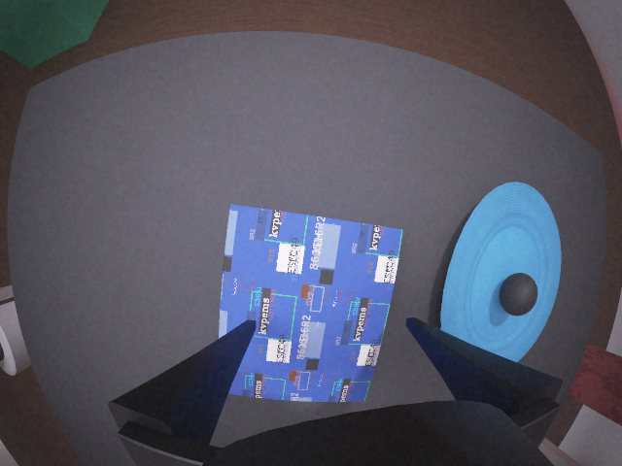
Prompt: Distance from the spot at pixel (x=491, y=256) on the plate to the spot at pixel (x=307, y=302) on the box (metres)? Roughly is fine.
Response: The distance is about 0.17 m.

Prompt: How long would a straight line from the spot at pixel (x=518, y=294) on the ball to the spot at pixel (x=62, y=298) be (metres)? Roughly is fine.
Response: ~0.39 m

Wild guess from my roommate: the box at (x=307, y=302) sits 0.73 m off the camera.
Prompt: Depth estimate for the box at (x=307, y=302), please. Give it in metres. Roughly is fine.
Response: Roughly 0.14 m from the viewpoint.

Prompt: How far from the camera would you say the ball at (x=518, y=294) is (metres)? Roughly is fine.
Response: It's roughly 0.15 m from the lens.

